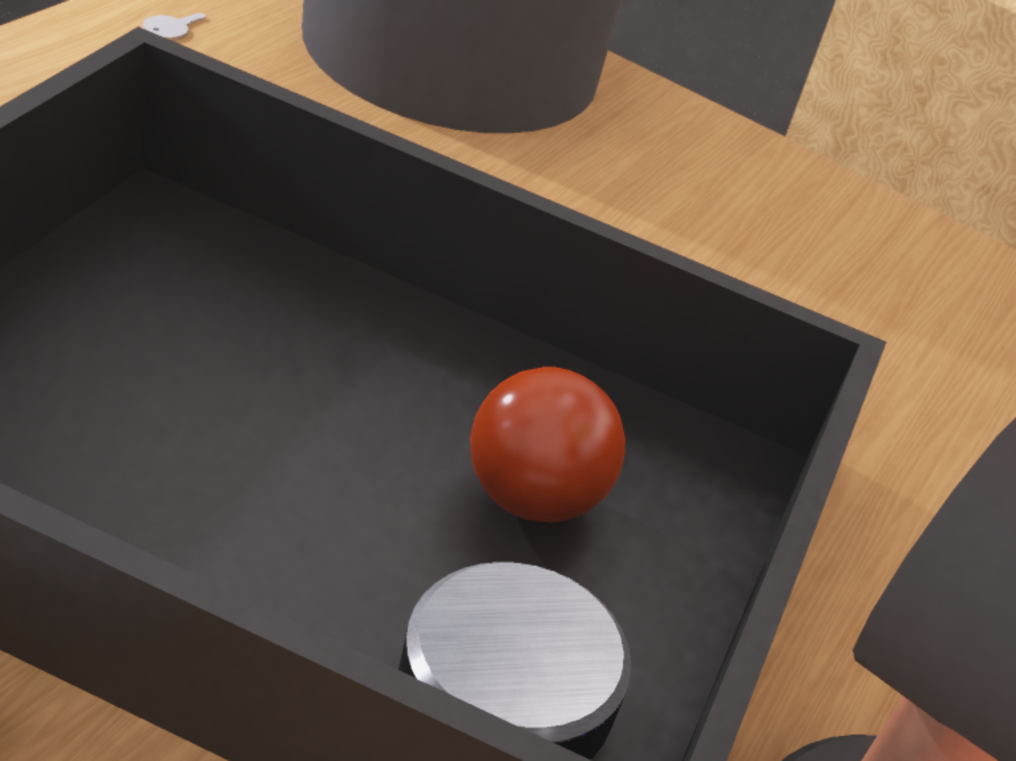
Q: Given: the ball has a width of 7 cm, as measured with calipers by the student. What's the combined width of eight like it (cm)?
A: 56
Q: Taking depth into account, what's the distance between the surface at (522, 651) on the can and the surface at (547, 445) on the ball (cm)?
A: 10.2
